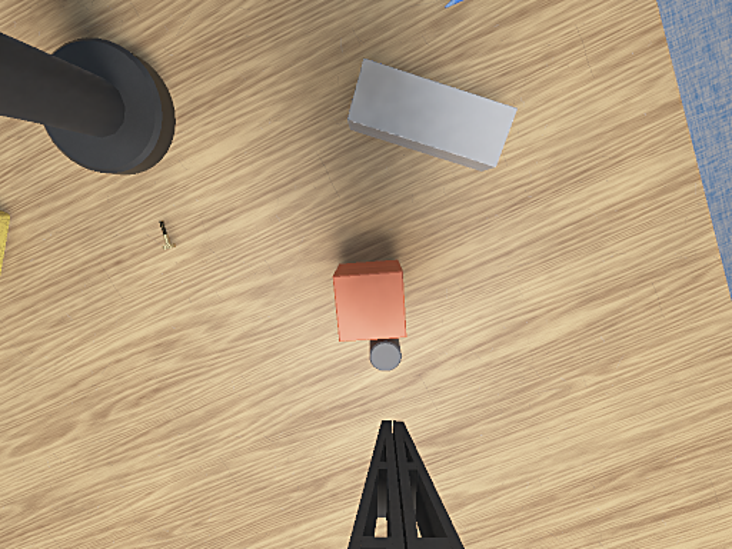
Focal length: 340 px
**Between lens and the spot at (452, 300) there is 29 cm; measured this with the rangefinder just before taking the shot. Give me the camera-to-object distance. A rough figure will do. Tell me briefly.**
The depth at the spot at (452, 300) is 29 cm.

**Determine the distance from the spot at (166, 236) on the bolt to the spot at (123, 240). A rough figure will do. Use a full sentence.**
A straight line from the spot at (166, 236) on the bolt to the spot at (123, 240) would be 4 cm long.

